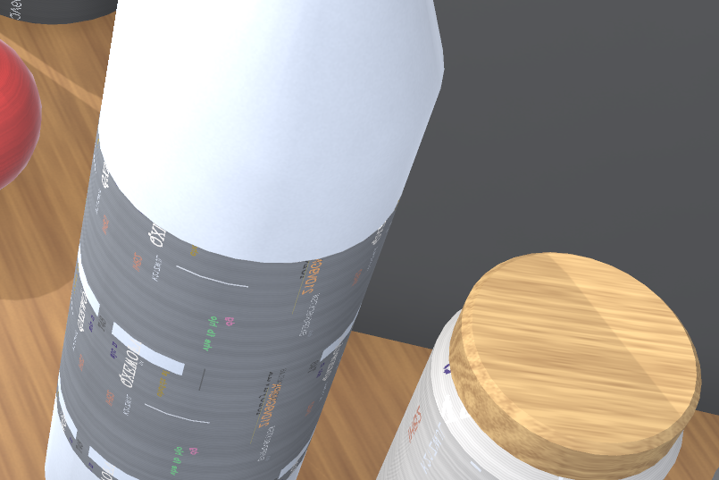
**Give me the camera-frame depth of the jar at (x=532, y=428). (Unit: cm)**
About 37 cm

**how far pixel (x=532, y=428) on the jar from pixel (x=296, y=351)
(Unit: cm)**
About 7 cm

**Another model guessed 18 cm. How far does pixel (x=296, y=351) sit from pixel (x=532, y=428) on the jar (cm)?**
About 7 cm

